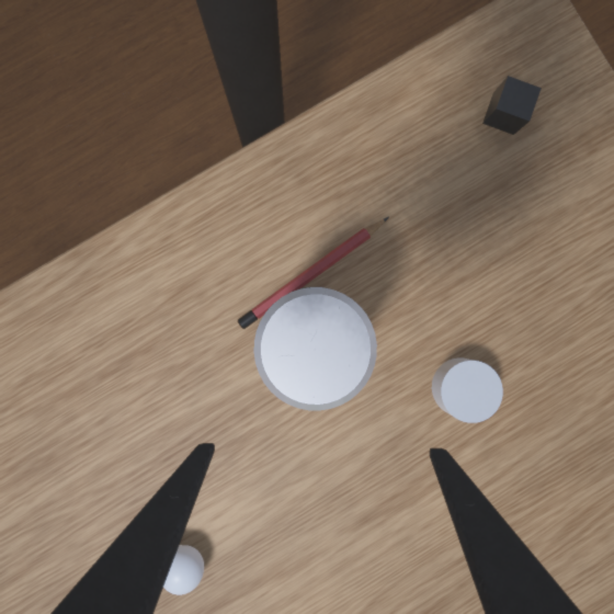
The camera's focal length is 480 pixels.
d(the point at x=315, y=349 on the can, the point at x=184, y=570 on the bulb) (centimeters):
21
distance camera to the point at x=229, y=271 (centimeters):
37
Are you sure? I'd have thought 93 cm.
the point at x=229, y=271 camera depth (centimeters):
37
